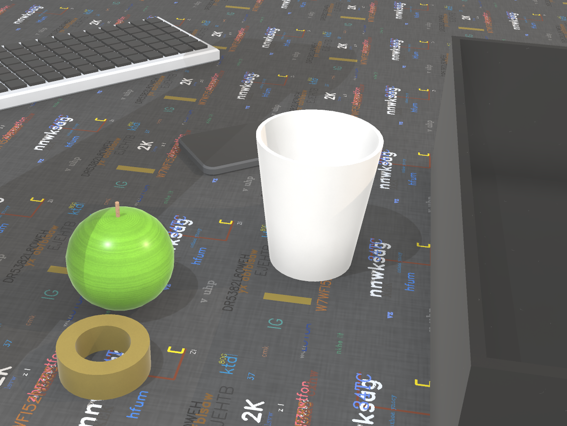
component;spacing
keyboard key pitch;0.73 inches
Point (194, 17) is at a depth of 41.2 inches.
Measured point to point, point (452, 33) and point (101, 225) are 26.1 inches apart.
